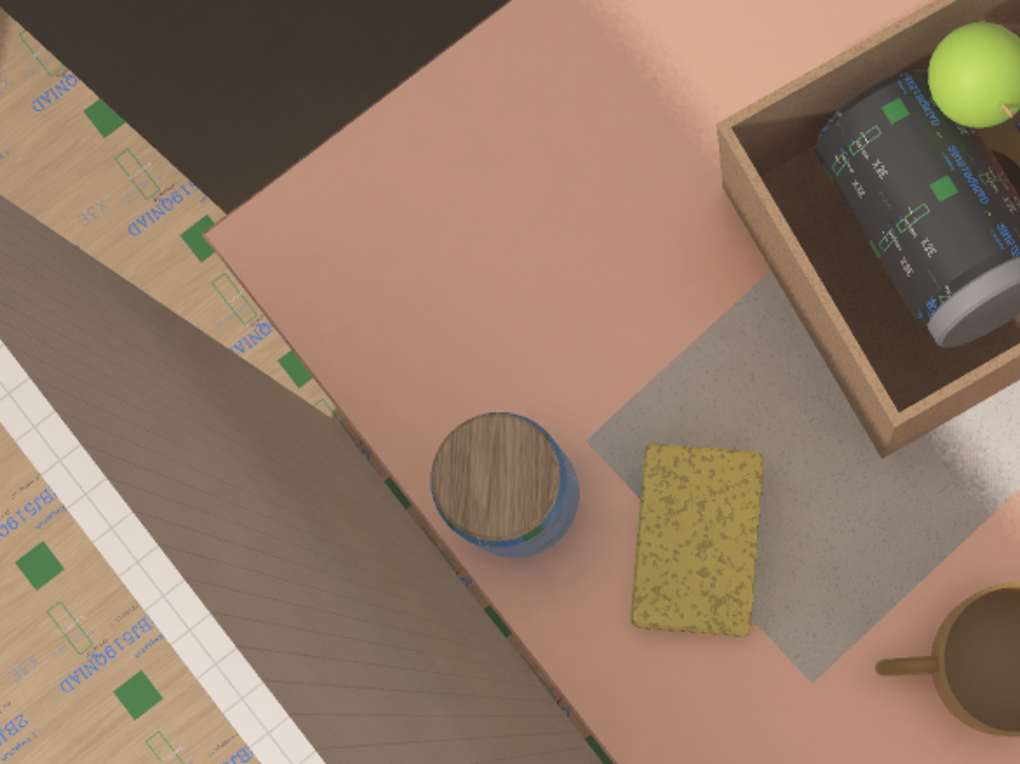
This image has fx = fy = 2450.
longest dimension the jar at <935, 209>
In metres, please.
Roughly 0.16 m
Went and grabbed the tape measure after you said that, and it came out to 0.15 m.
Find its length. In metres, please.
0.15 m
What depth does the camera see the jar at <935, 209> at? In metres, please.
Roughly 1.34 m
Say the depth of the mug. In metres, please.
Roughly 1.45 m
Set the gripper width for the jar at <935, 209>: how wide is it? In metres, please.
Roughly 0.08 m
